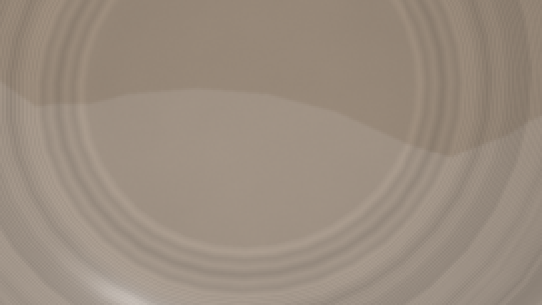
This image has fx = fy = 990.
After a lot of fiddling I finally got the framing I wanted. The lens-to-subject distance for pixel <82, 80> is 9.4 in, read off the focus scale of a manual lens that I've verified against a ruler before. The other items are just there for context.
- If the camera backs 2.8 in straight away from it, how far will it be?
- That comes to 12.2 in.
